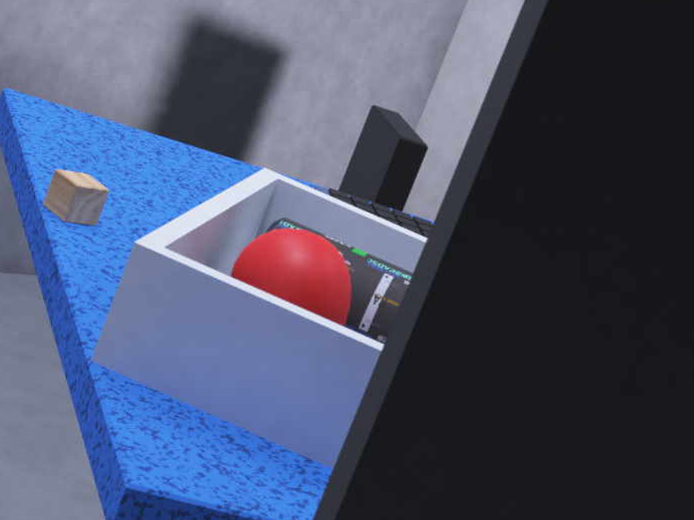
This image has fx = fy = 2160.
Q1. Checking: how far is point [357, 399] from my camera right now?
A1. I'd say 120.9 centimetres.

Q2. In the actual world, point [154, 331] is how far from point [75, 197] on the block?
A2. About 26.8 centimetres, straight-line.

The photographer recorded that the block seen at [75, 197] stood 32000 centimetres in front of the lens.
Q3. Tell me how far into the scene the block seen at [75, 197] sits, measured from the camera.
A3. It looks closer to 147.1 centimetres, so I'd double-check that 32000 centimetres.

